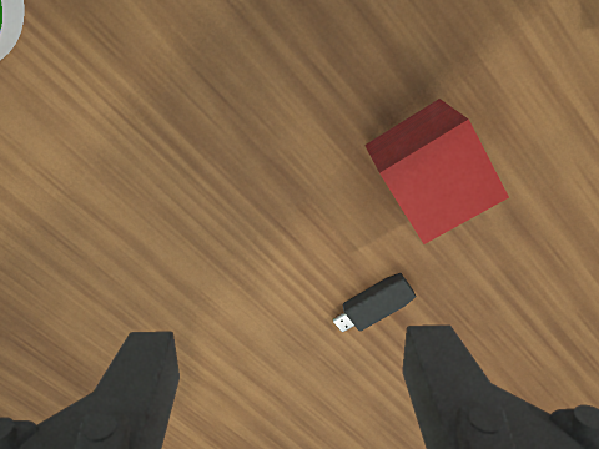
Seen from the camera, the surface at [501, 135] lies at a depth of 191 mm.
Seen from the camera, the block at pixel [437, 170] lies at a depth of 163 mm.
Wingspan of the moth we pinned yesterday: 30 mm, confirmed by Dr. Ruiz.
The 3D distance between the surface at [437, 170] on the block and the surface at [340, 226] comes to 53 mm.
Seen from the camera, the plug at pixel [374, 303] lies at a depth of 212 mm.
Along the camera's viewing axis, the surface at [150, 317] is 220 mm out.
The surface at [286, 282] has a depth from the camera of 215 mm.
